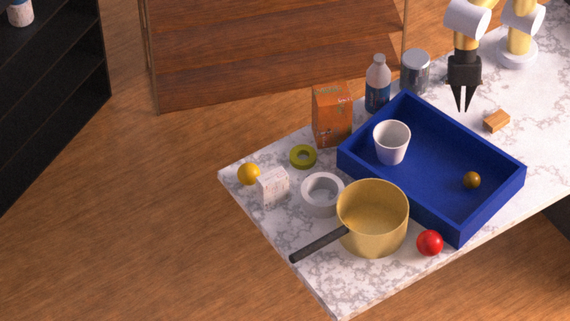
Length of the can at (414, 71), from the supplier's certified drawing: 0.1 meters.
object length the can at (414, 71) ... 0.1 meters
